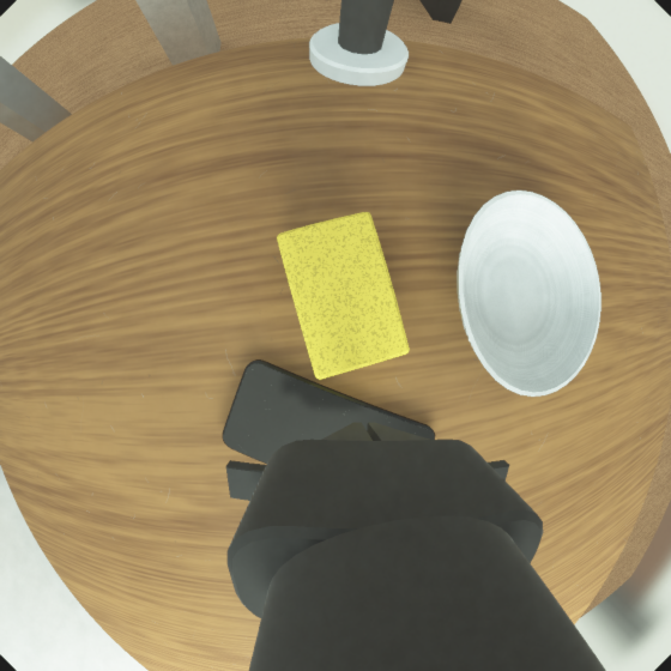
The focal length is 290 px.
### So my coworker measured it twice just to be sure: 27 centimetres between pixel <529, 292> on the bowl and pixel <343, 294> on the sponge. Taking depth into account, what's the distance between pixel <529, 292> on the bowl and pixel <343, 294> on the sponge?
27 centimetres

